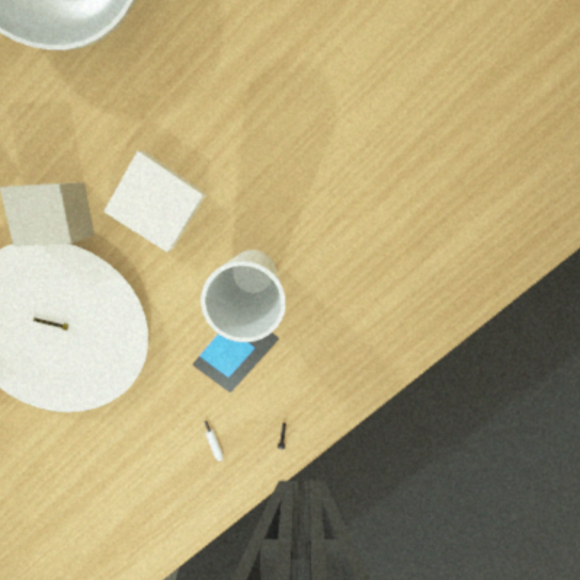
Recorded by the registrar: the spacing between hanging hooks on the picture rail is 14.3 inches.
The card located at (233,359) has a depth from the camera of 19.4 inches.
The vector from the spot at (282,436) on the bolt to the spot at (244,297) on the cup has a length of 6.9 inches.
